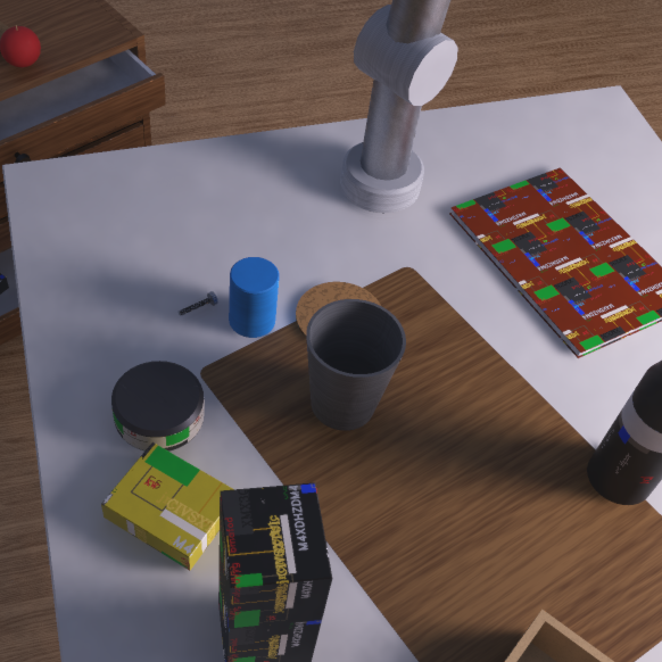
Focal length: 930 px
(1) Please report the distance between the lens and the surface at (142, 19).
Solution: 2.495 metres.
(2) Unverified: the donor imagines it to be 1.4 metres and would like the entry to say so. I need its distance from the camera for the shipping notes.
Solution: 2.495 metres.
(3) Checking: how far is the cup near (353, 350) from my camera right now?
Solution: 0.882 metres.
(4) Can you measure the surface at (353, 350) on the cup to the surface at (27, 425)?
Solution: 0.992 metres.
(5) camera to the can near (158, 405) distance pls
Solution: 0.83 metres.
